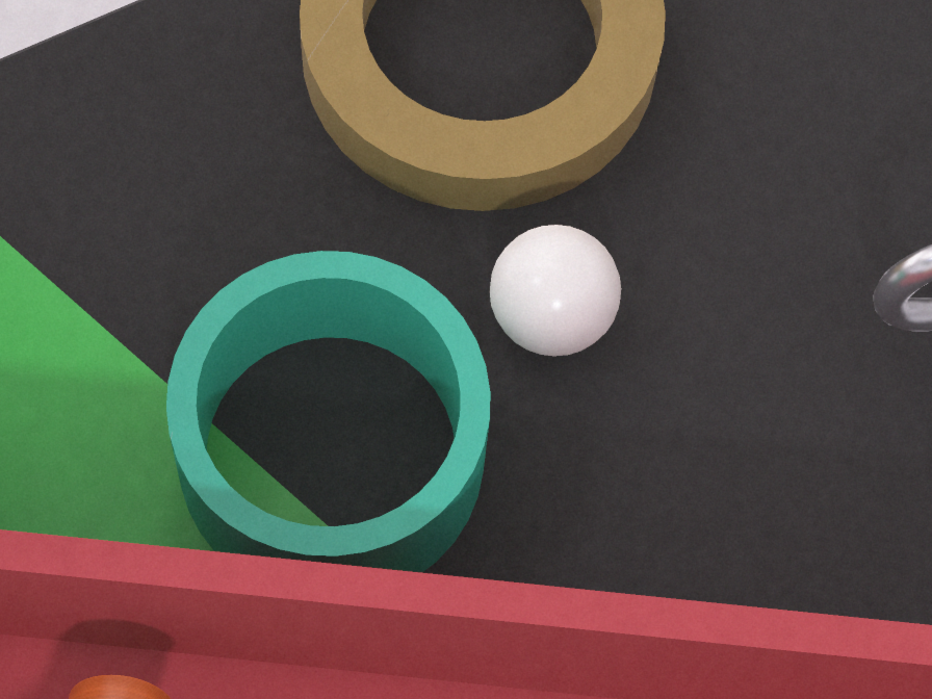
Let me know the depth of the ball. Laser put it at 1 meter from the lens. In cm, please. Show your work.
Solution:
Distance from the camera ≈ 100.0 cm, as given
No estimate is needed, so the answer is 100.0 cm.
